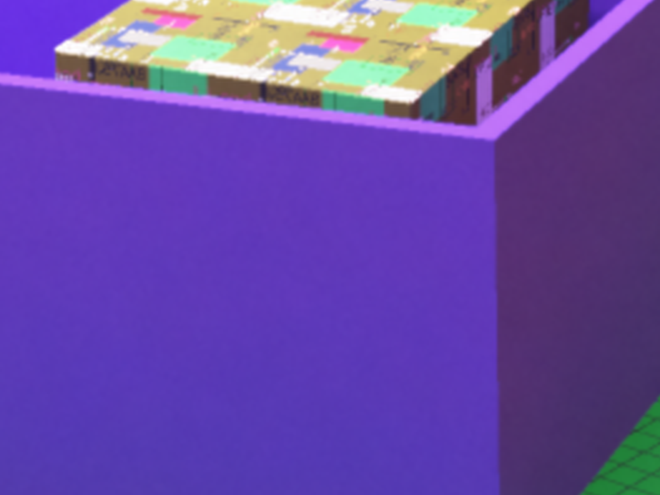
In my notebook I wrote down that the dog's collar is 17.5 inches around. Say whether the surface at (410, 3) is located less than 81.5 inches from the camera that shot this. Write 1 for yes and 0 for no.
1

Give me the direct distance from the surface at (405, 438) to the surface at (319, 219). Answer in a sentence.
Going straight from the surface at (405, 438) to the surface at (319, 219) covers 3.3 inches.

